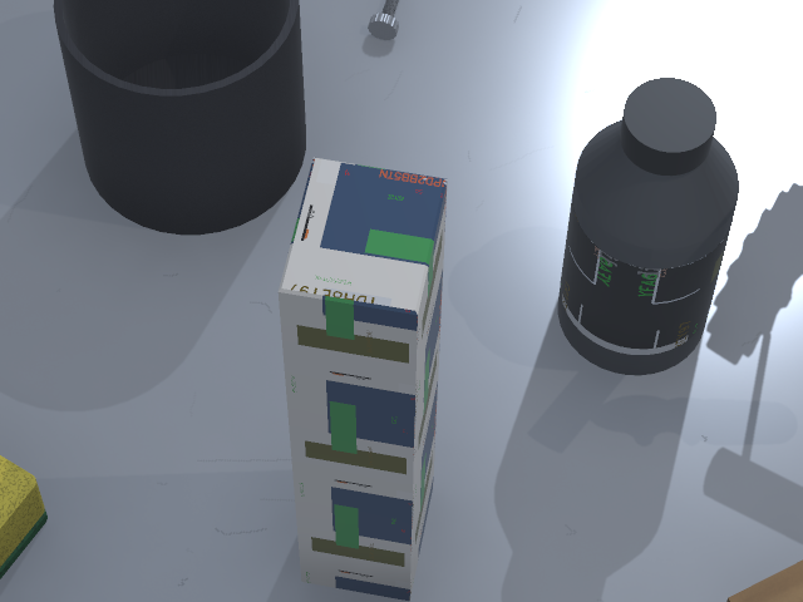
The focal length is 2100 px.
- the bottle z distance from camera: 69 cm.
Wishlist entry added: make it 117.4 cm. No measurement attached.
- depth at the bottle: 69 cm.
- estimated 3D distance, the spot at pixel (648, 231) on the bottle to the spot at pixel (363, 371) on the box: 14.5 cm.
